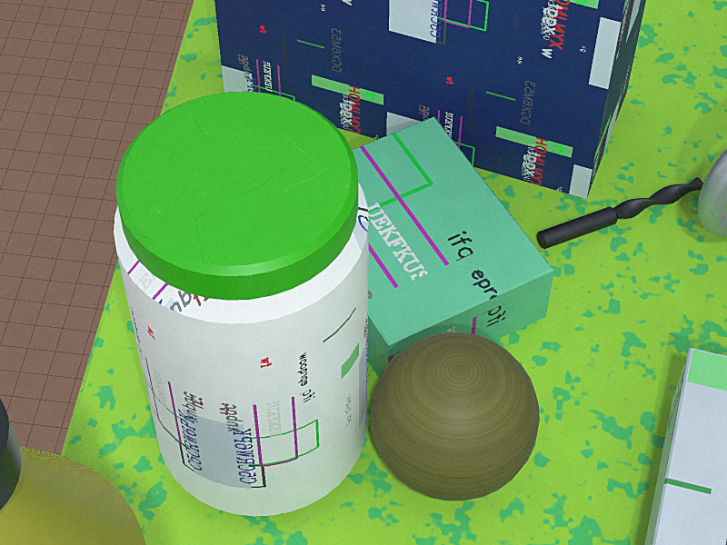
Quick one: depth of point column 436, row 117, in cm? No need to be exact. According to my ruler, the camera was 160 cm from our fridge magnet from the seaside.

About 58 cm from the camera.

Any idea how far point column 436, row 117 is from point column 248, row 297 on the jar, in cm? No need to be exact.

approx 20 cm

